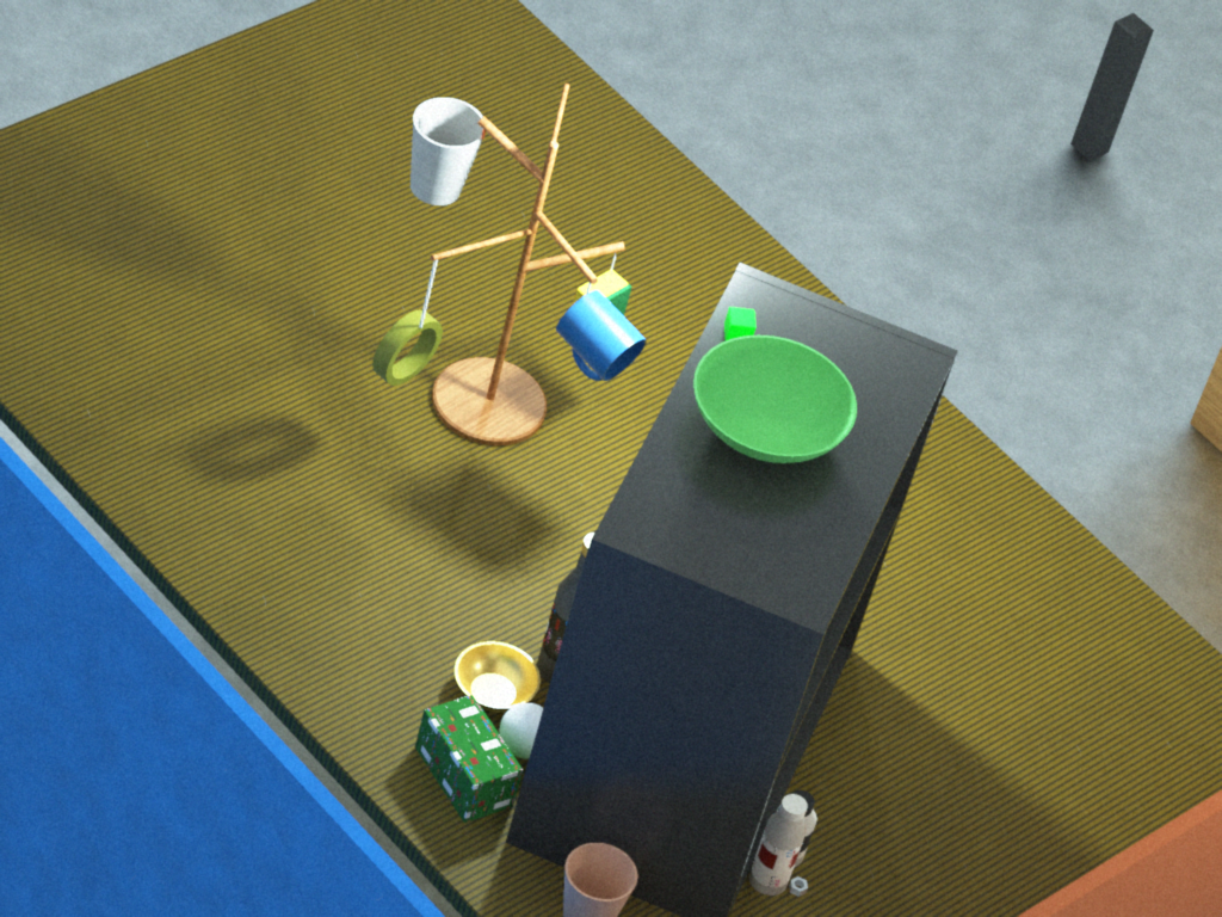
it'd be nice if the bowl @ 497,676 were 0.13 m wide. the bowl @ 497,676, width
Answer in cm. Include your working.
Distance ≈ 548.5 cm
Endpoints: (462, 690), (531, 660)
Size in the image = √((531 - 462)² + (690 - 660)²) = 75 px
Focal length ≈ 4540 px
Real size = distance × size in the image / focal length = 548.5 × 75 / 4540 = 9.1 cm
